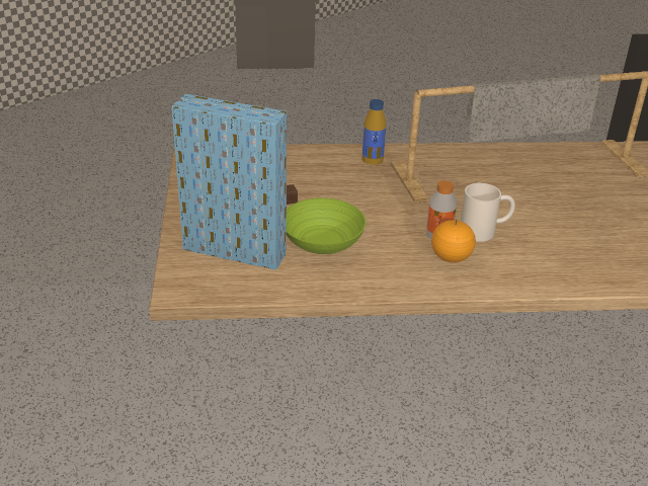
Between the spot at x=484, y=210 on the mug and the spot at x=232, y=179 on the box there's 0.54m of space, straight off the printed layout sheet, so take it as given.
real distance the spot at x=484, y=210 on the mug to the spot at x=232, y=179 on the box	0.54m
